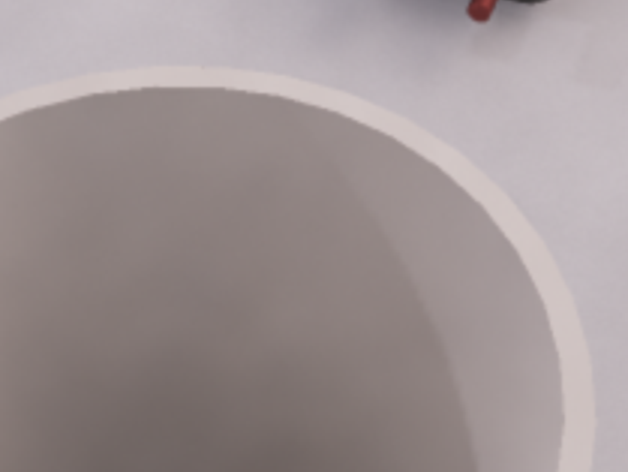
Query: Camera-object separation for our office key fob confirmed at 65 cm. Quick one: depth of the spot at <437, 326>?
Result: 17.7 cm
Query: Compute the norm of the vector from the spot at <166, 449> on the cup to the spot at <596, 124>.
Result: 10 cm
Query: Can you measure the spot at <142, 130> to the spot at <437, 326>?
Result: 4 cm
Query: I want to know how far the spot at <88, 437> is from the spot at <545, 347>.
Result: 7.6 cm
